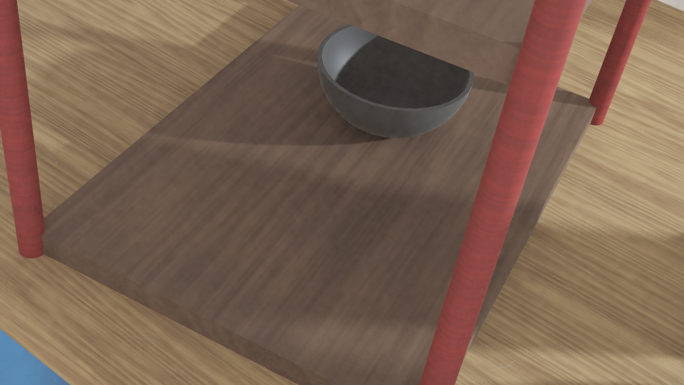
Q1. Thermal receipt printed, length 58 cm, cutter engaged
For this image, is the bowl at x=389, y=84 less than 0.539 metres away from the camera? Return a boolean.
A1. false

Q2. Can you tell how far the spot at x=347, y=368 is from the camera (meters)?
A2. 0.485 metres

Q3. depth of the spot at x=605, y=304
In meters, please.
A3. 0.565 metres

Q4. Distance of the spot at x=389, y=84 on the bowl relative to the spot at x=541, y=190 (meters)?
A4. 0.138 metres

